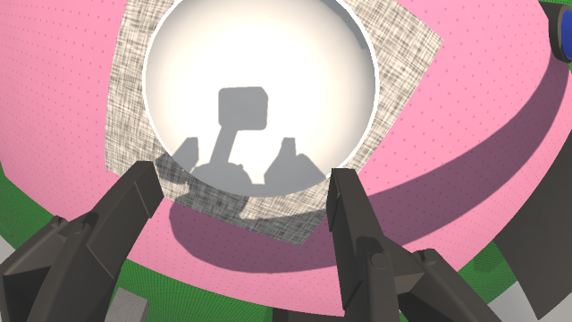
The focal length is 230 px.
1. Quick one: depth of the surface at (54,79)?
about 184mm
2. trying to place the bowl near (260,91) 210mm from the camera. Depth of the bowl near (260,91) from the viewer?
about 203mm
